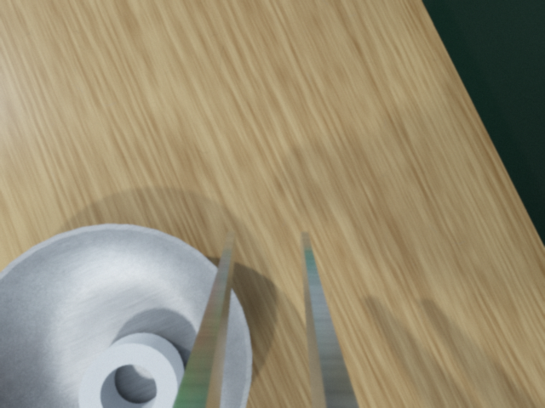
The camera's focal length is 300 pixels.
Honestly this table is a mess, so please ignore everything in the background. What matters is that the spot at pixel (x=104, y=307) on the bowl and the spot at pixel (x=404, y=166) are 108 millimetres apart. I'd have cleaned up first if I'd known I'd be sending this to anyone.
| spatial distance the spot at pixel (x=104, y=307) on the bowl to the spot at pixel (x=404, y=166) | 108 millimetres. |
